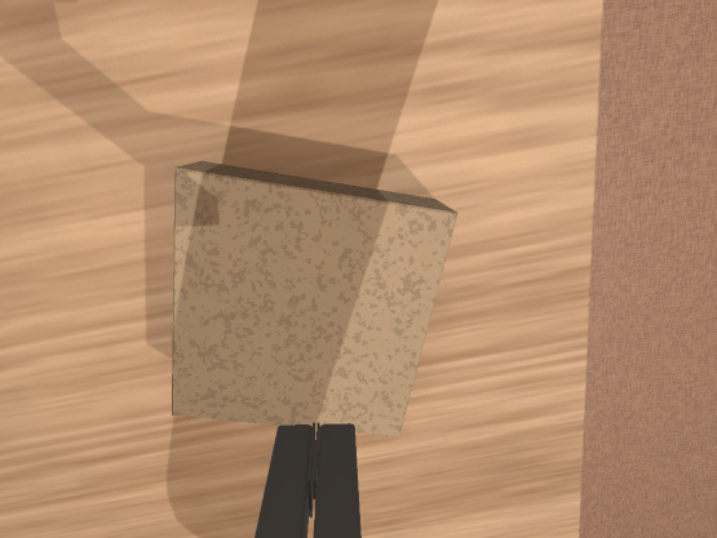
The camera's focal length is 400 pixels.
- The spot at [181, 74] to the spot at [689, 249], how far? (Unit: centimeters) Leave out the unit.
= 119.1
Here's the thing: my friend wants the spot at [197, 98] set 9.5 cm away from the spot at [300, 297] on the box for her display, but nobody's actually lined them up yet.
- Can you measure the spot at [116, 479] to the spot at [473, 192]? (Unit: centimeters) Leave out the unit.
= 27
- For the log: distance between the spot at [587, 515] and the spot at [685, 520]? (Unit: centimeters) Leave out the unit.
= 34.7
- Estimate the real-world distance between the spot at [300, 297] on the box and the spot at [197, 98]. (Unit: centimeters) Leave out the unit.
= 9.9
